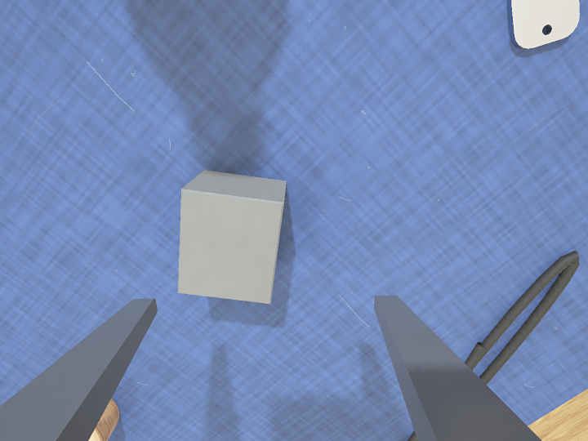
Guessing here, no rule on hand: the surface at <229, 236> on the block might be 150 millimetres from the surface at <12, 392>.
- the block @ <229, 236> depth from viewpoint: 145 millimetres
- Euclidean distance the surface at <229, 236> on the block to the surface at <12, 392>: 193 millimetres
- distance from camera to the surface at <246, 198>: 141 millimetres
